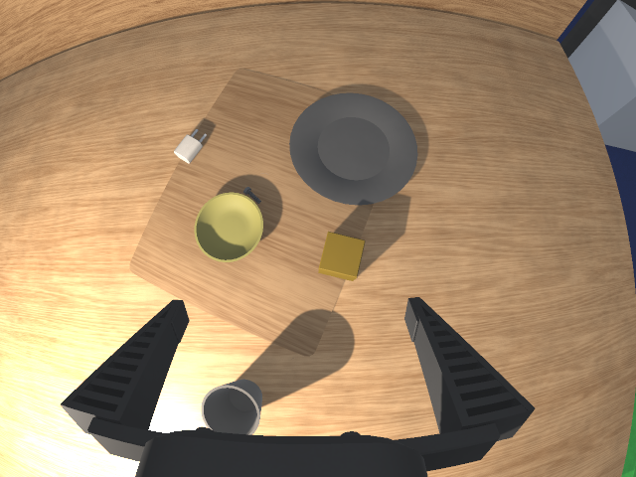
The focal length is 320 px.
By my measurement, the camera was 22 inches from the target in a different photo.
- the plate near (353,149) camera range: 18.4 inches
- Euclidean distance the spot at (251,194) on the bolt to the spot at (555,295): 20 inches
